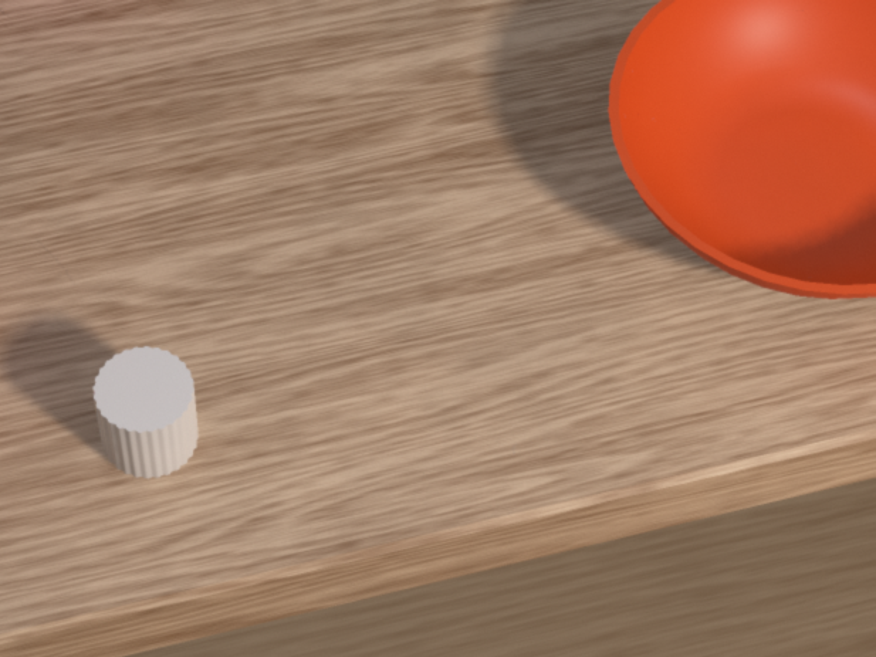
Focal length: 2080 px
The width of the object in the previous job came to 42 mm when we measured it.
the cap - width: 27 mm
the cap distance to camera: 566 mm
